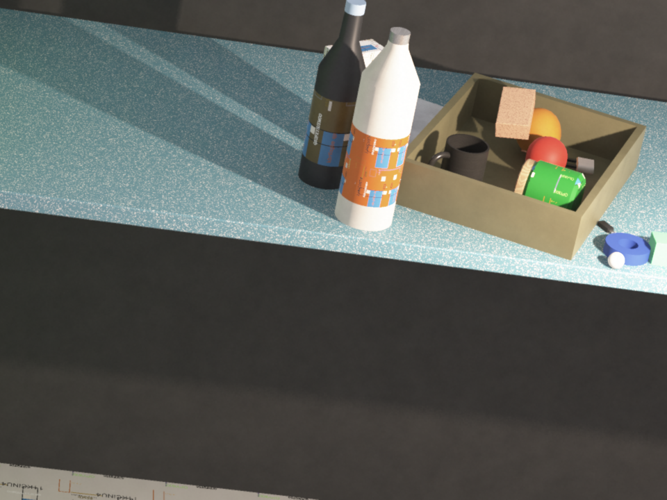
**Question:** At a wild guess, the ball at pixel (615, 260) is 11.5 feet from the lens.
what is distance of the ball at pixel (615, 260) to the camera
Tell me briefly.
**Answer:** Maybe 14 feet.

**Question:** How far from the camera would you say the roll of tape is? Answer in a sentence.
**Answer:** That's 14.3 feet.

